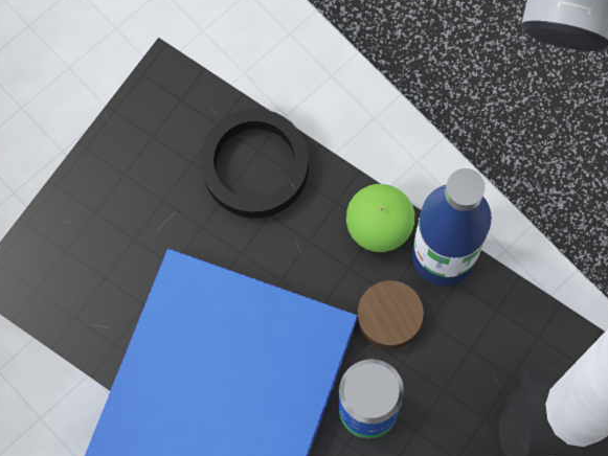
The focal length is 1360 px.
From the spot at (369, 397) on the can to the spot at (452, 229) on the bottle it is 0.15 m.
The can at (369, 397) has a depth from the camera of 1.11 m.
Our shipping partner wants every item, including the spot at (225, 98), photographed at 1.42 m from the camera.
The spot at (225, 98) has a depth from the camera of 1.32 m.
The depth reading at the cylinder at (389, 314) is 1.24 m.
